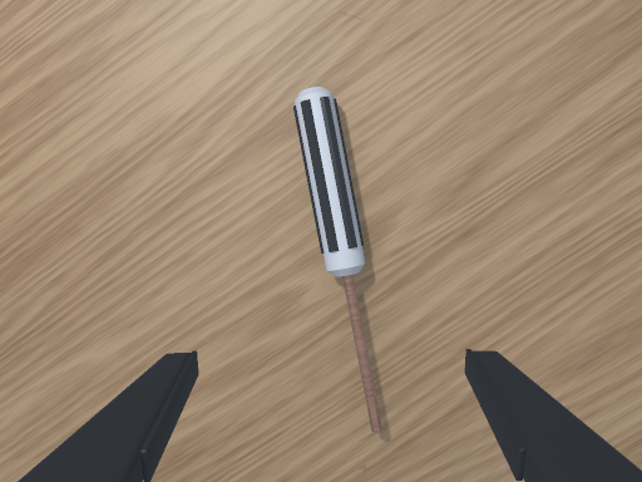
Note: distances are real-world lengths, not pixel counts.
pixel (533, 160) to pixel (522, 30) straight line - 5 cm
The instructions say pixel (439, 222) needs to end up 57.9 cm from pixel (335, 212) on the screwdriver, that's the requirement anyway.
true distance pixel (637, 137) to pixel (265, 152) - 14.5 cm
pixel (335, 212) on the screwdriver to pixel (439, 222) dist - 4.3 cm
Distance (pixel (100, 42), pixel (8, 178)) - 7.1 cm
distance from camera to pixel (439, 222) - 22.3 cm
